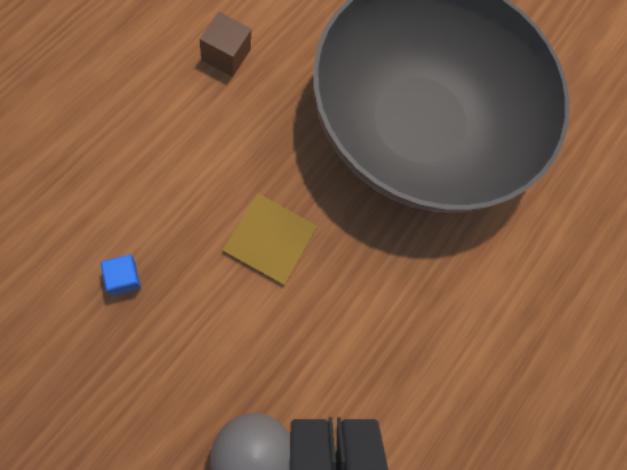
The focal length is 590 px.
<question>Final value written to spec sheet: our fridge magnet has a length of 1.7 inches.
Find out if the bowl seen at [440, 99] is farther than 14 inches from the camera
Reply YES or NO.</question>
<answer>YES.</answer>
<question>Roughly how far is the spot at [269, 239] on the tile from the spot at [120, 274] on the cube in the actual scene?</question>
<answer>Approx. 4 inches.</answer>
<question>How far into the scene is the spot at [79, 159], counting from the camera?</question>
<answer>Approx. 15 inches.</answer>
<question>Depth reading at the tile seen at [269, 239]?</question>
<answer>Approx. 15 inches.</answer>
